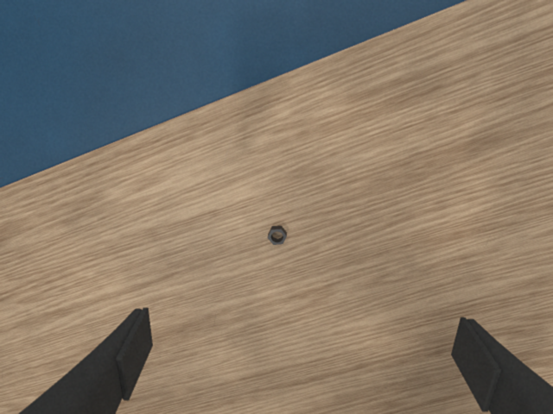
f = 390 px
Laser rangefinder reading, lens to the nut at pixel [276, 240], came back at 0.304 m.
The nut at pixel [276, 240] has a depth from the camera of 0.304 m.
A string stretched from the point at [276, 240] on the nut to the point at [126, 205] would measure 0.12 m.
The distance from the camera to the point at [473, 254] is 0.304 m.
